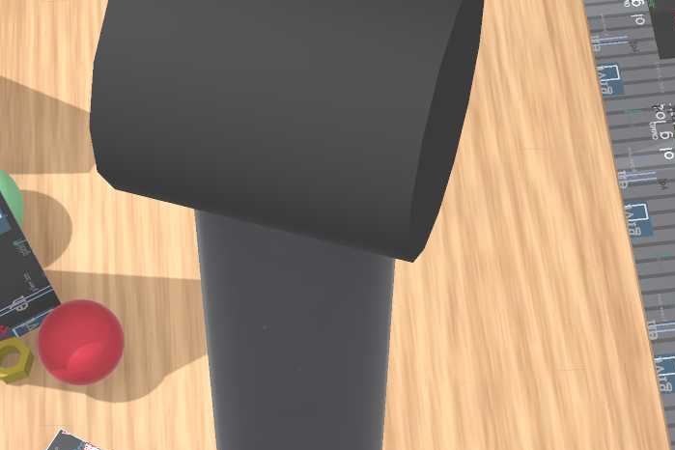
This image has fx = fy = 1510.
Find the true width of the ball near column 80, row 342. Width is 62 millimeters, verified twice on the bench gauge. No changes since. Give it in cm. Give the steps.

Actual size ~ 6.2 cm (your figure)
No estimate is needed, so the answer is 6.2 cm.
